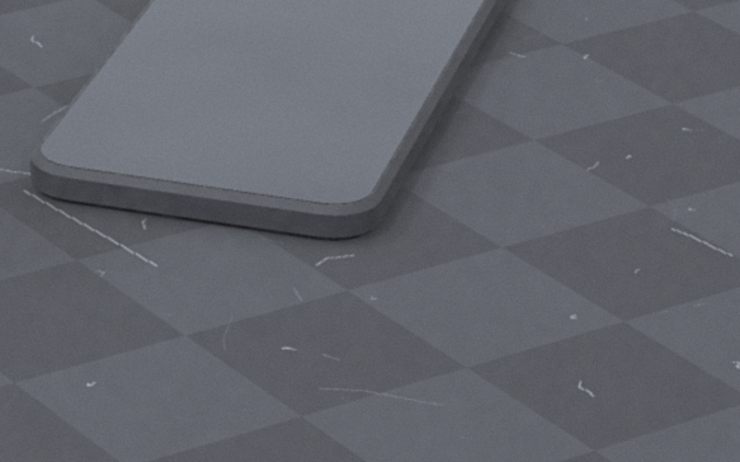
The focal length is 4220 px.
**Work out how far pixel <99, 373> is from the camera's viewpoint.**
80.5 centimeters

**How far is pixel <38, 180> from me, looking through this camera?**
87.5 centimeters

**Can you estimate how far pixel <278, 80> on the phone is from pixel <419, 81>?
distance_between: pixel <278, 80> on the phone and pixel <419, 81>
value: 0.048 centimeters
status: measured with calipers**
About 3.1 centimeters, going by the photo. Is 0.048 centimeters a typo?

